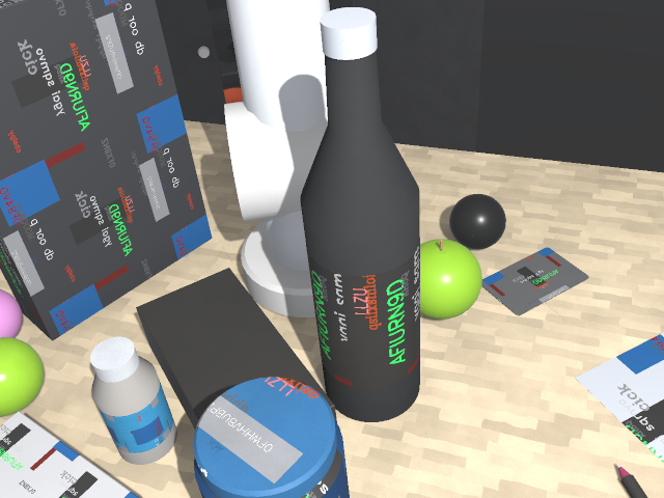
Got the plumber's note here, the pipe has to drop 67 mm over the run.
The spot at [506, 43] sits 2529 mm from the camera.
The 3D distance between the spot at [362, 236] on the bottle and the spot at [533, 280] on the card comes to 278 mm.
